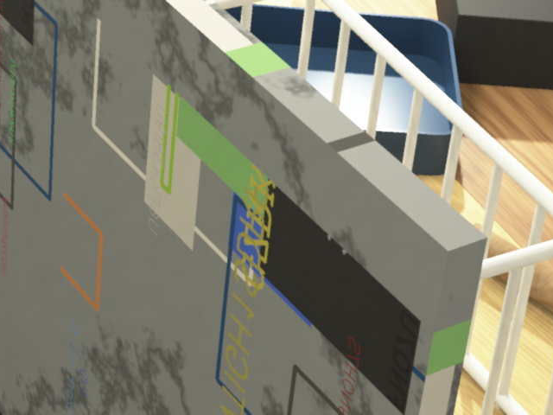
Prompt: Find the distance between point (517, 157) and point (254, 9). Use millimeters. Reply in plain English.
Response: A string stretched from point (517, 157) to point (254, 9) would measure 250 millimeters.

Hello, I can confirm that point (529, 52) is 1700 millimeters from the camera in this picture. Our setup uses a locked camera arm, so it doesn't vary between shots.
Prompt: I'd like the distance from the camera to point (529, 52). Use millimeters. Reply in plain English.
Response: The depth of point (529, 52) is 1700 millimeters.

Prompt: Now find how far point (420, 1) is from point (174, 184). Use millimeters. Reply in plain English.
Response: The segment joining point (174, 184) and point (420, 1) has a length of 846 millimeters.

